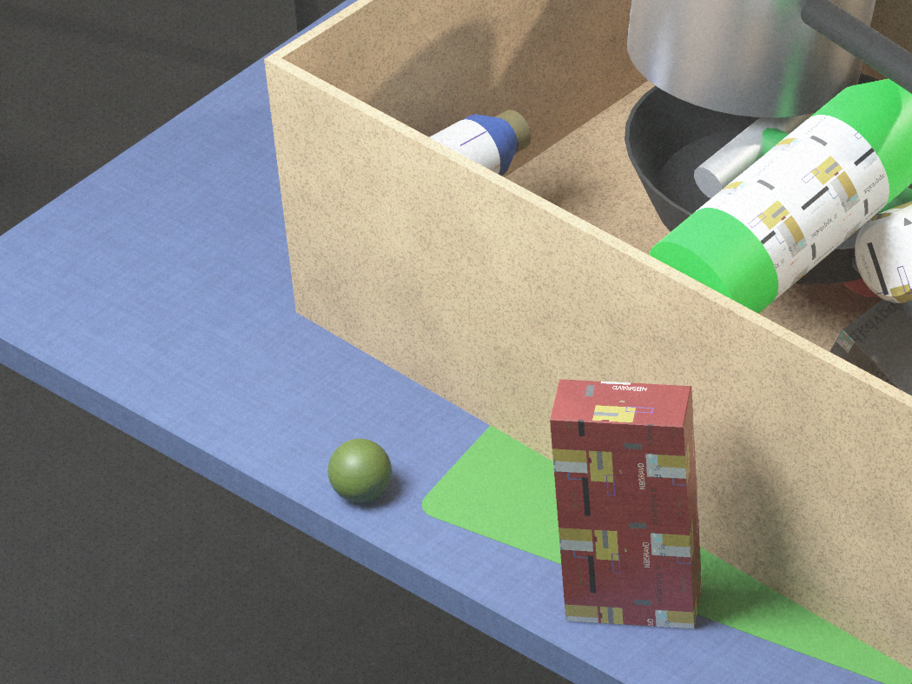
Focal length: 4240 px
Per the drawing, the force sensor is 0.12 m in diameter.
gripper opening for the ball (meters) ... 0.04
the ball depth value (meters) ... 2.81
